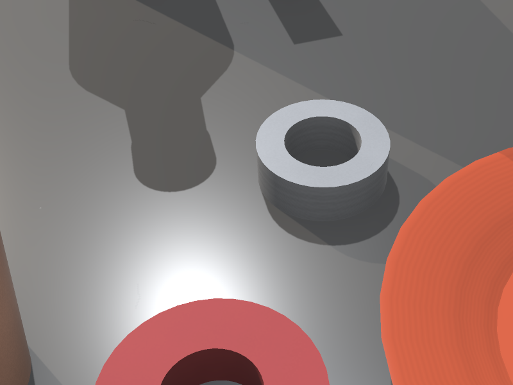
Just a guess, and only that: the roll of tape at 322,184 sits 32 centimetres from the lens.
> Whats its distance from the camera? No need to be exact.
28 centimetres, roughly.
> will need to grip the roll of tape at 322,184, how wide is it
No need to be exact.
5 centimetres wide.
